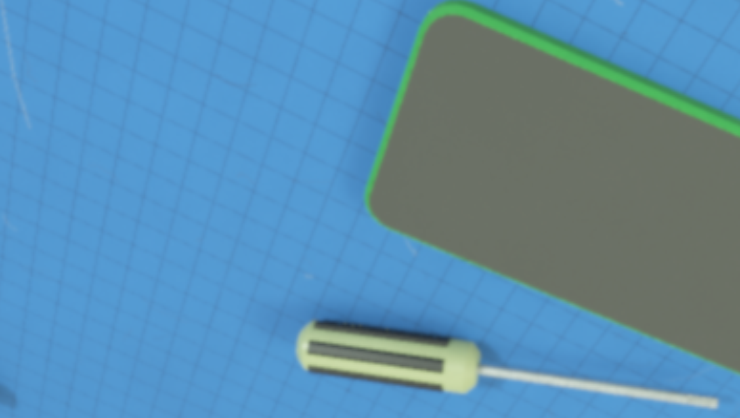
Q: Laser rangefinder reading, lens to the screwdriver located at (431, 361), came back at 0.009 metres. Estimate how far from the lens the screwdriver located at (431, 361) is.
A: Roughly 0.285 metres. The 0.009 metres figure must have the wrong number or unit.
